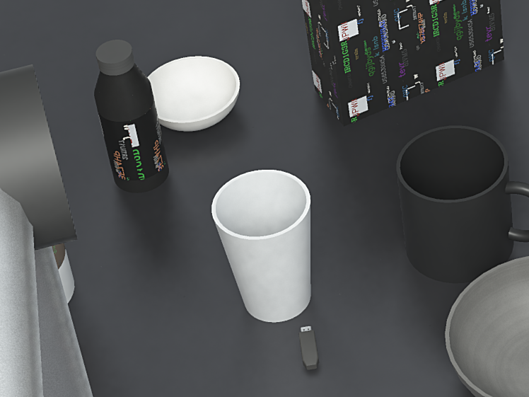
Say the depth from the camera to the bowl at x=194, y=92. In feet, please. 6.4 feet
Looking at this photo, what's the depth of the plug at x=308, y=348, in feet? 5.6 feet
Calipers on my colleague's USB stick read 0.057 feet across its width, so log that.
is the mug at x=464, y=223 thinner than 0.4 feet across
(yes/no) Yes
